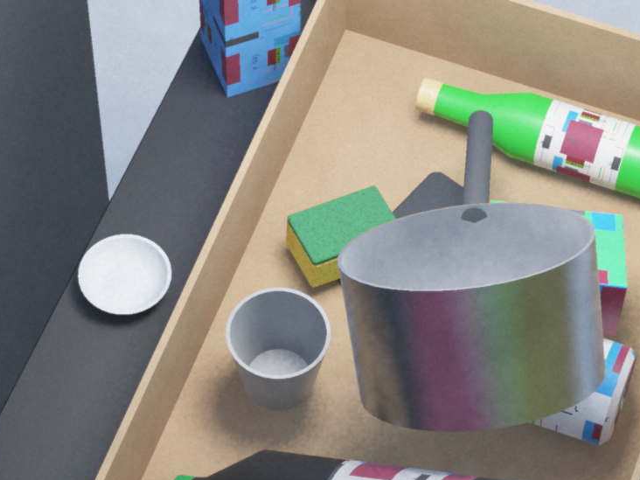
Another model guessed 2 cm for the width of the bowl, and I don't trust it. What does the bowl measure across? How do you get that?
Distance: about 237.0 cm
Opposite edges: (79, 274), (170, 274)
Size in pixels = 170 - 79 = 91 px
Focal length: about 2750 px
Actual size = distance * size in pixels / focal length = 237.0 * 91 / 2750 = 7.8 cm
